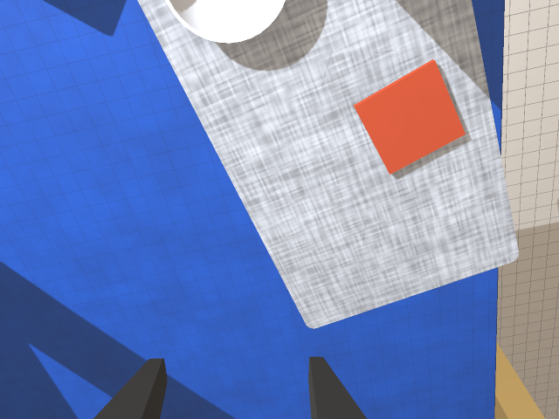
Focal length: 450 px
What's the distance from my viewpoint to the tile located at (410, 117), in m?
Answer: 0.414
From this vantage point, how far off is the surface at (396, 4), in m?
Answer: 0.374
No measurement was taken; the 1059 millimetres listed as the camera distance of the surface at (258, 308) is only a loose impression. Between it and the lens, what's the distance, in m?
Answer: 0.524
